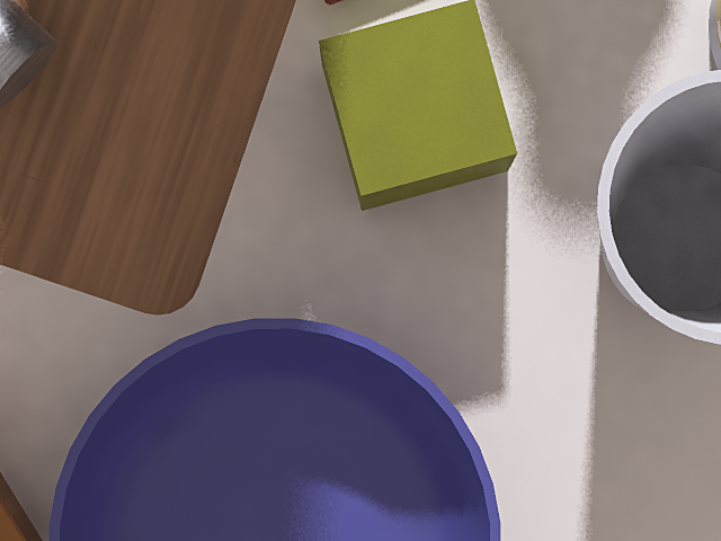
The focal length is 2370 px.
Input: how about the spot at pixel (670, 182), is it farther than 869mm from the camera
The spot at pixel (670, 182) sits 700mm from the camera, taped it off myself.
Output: No
